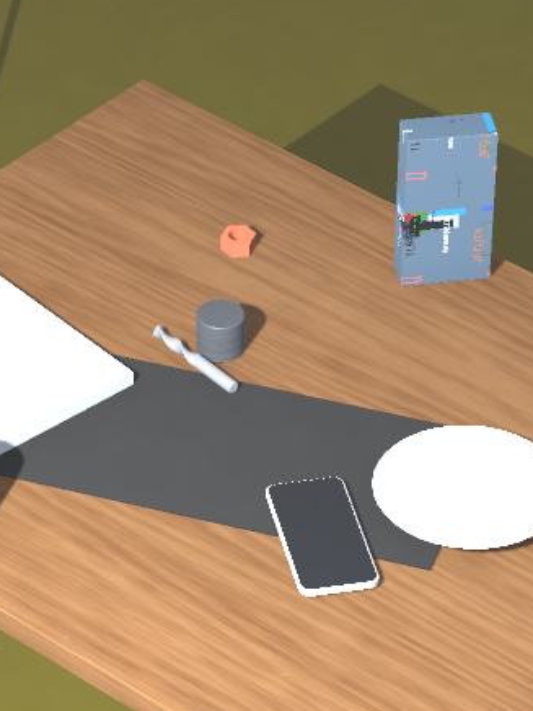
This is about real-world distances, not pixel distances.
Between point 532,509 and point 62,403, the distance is 0.48 m.
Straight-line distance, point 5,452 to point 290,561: 0.32 m.
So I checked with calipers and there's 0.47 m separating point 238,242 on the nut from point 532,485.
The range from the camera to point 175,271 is 4.16 m.
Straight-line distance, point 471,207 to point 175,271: 0.31 m.
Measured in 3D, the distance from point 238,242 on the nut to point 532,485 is 0.47 m.
